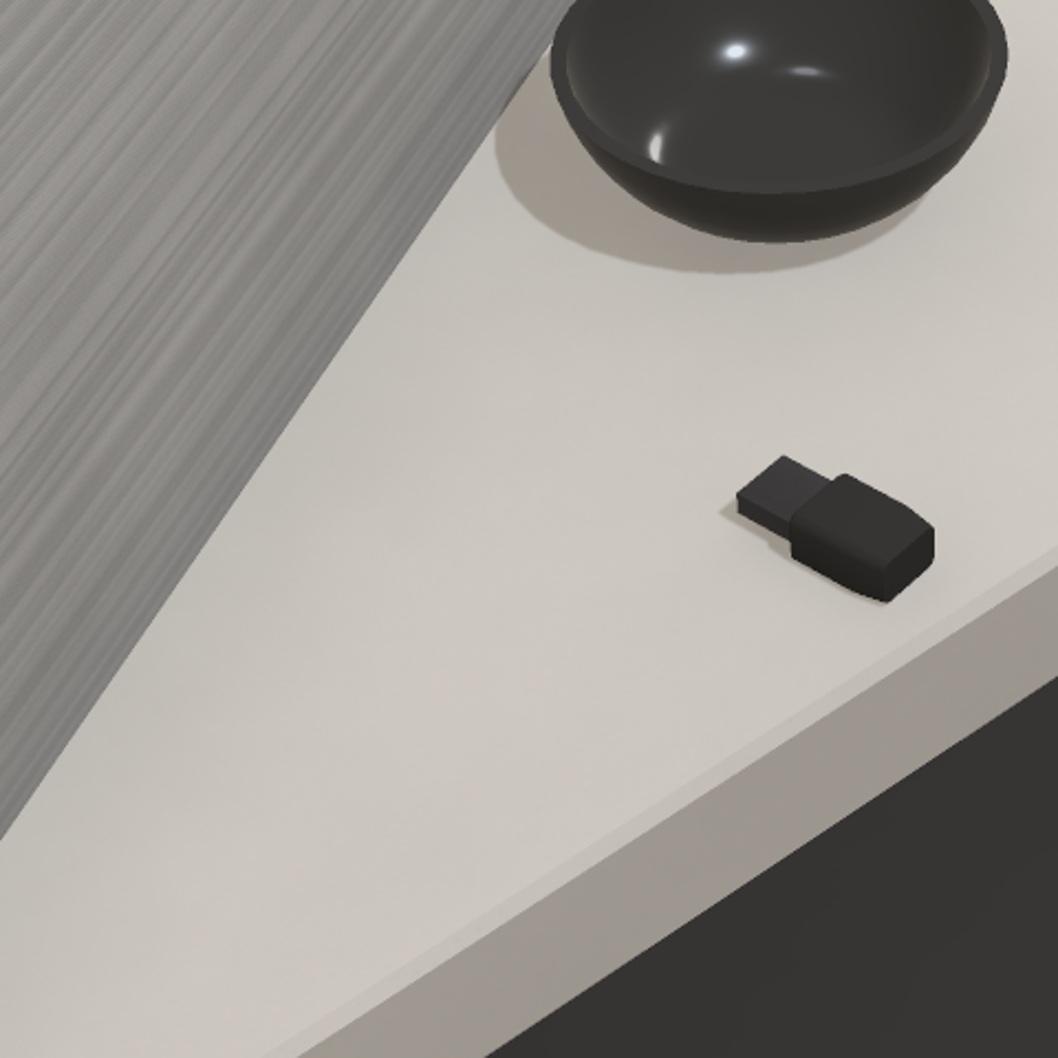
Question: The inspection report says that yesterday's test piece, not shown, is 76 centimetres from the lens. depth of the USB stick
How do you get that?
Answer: Physical size ~ 1.6 cm
Opposite edges: (812, 567), (858, 482)
Size in pixels = sqrt((858 - 812)**2 + (567 - 482)**2) = 97 px
Focal length ~ 3540 px
Distance from the camera = focal length * physical size / size in pixels = 3540 * 1.6 / 97 = 58.4 cm
